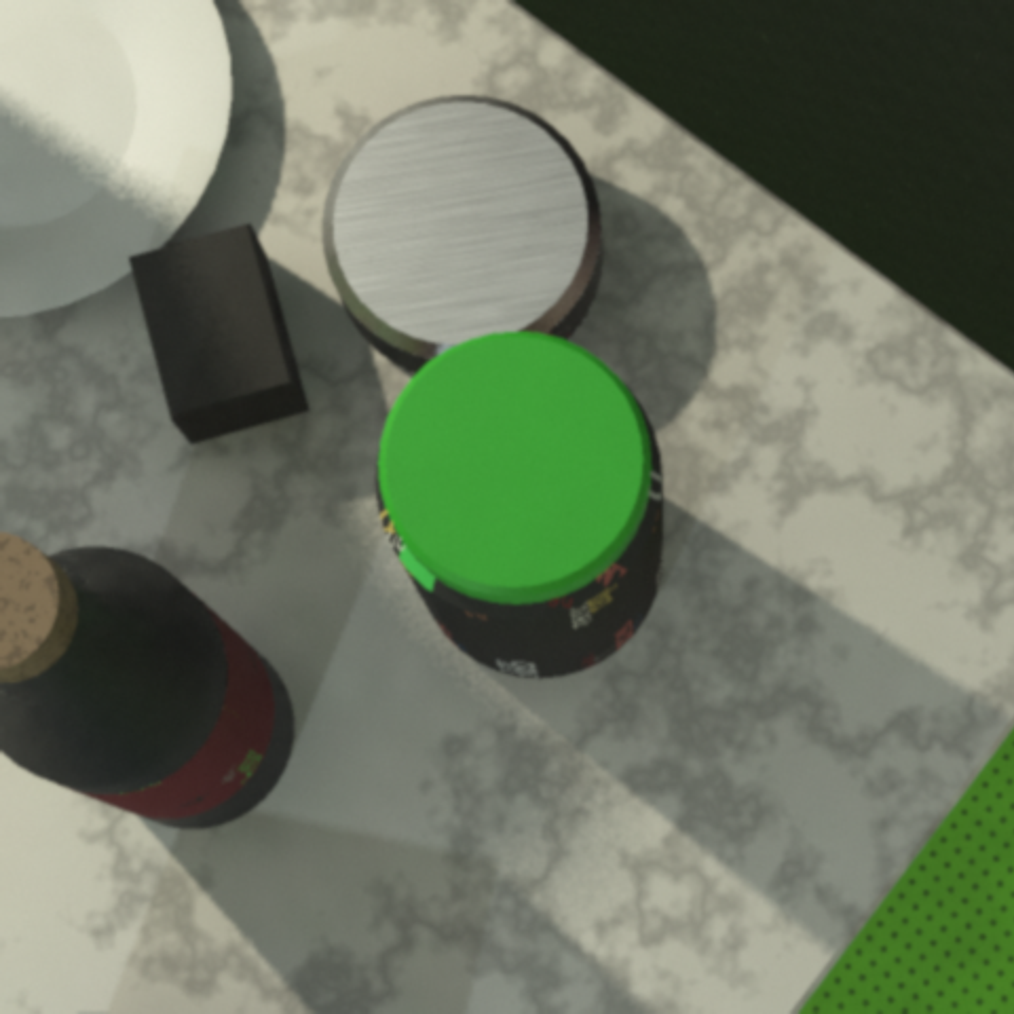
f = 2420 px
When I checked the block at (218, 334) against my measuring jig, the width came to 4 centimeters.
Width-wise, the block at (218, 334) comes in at 4 centimeters.
